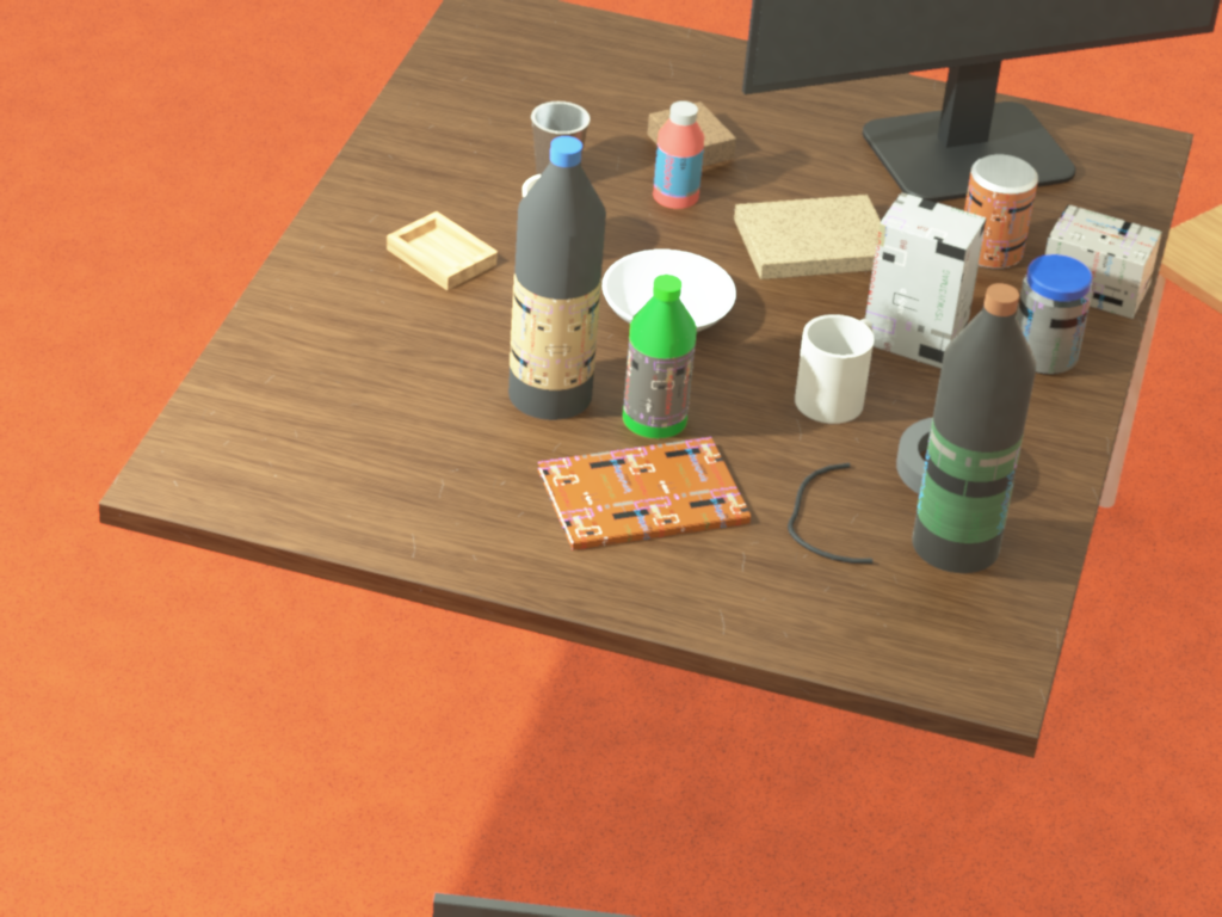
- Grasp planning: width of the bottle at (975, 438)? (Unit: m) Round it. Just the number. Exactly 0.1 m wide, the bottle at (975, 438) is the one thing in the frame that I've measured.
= 0.1
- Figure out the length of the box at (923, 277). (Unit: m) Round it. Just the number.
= 0.2
